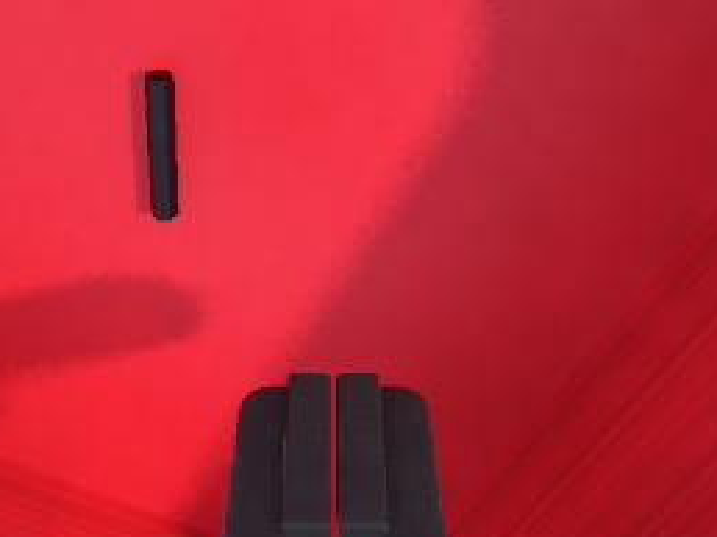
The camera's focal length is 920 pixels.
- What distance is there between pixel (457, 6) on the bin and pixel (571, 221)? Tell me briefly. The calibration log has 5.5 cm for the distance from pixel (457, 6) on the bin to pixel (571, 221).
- 5.5 cm, as you mentioned.
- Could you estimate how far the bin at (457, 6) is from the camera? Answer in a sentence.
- That's 16.9 cm.
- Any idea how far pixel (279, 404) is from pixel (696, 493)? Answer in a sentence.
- It comes to 7.6 cm.
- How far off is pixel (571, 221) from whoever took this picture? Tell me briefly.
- Depth: 19.8 cm.
